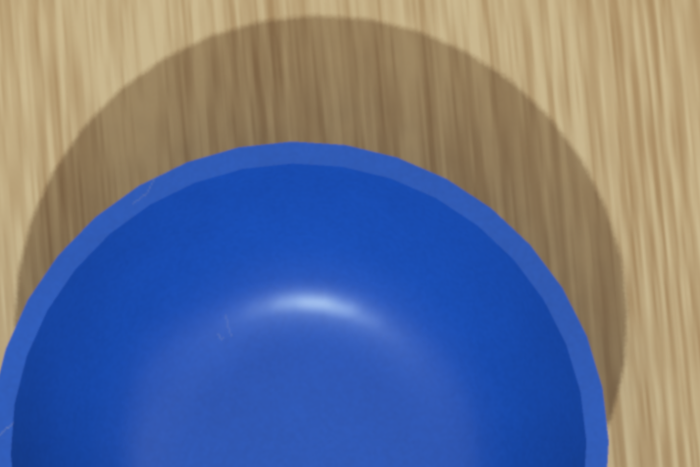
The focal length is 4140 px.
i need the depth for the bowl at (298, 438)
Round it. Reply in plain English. The camera sees the bowl at (298, 438) at a depth of 58 centimeters.
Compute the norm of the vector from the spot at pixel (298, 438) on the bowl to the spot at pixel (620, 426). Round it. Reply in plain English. As the crow flies, the spot at pixel (298, 438) on the bowl to the spot at pixel (620, 426) is 5 centimeters.
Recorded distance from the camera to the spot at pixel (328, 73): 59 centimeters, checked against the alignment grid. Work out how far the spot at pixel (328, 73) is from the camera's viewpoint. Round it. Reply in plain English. Relative to the camera, the spot at pixel (328, 73) sits at a depth of 59 centimeters.
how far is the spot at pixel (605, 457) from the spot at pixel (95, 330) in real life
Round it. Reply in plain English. The straight-line distance between the spot at pixel (95, 330) and the spot at pixel (605, 457) is 7 centimeters.
